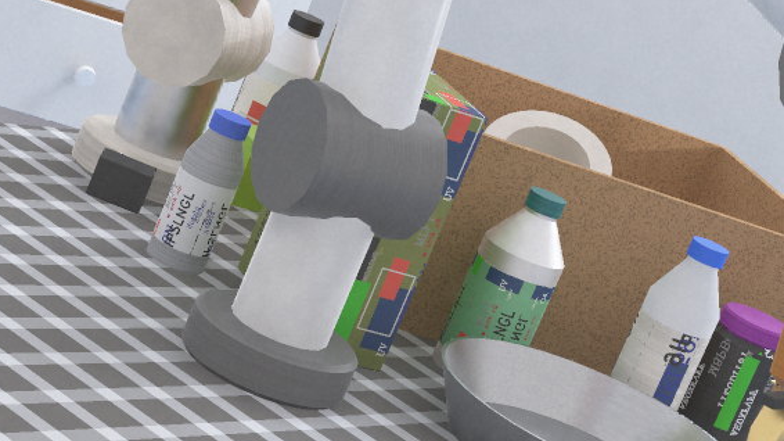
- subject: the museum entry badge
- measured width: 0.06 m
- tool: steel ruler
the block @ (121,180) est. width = 0.04 m.
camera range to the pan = 2.02 m.
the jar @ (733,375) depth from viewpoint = 2.08 m.
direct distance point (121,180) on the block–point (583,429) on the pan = 0.41 m.
